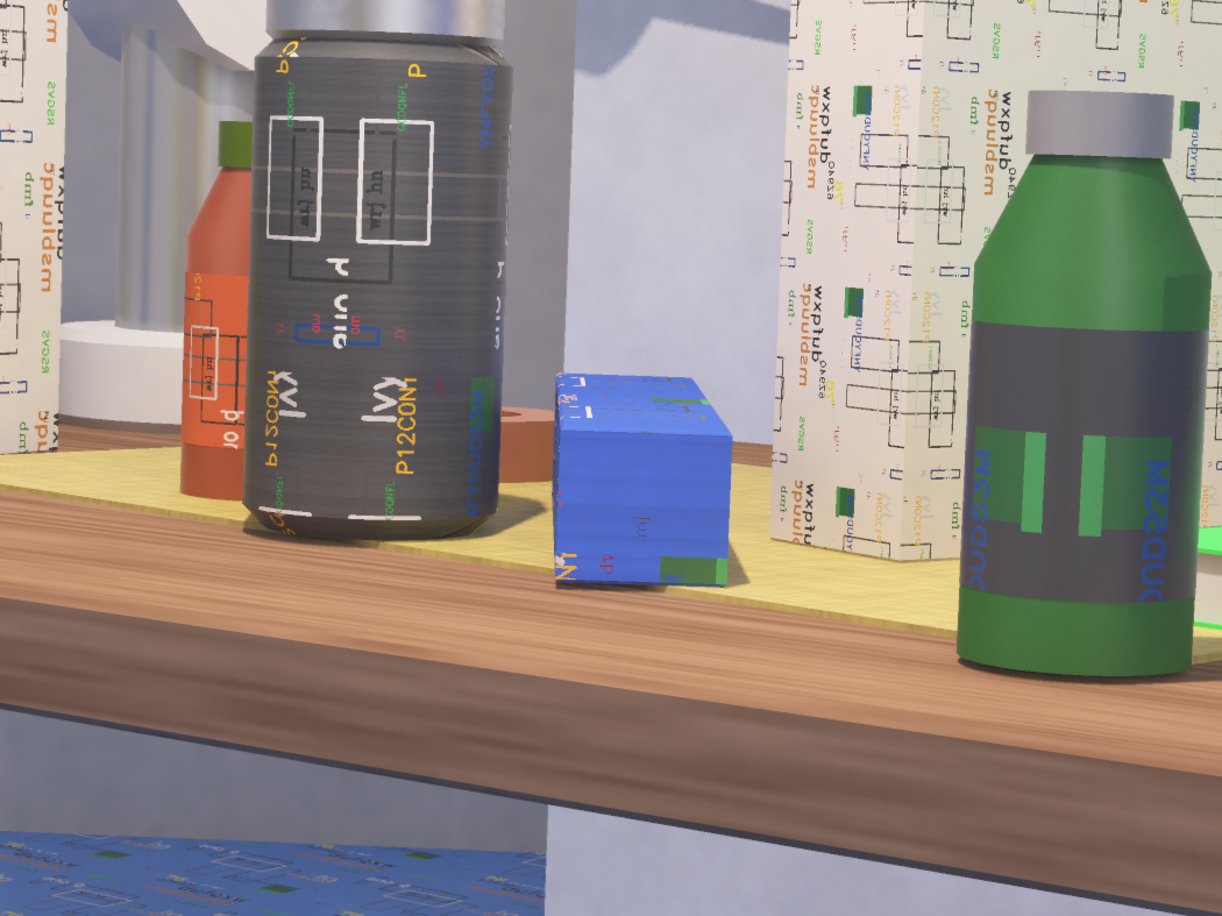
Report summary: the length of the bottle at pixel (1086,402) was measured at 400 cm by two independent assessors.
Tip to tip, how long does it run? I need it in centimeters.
Roughly 11.8 cm. The 400 cm figure must have the wrong number or unit.
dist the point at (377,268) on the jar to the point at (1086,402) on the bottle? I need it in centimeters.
24.5 cm
